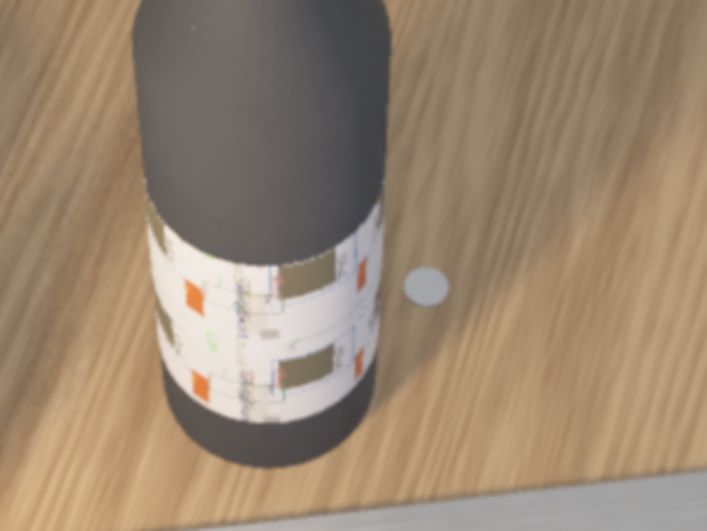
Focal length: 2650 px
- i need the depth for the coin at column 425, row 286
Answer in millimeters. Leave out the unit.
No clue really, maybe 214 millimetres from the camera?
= 1115
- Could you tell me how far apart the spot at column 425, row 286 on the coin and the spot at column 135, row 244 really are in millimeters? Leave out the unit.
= 125
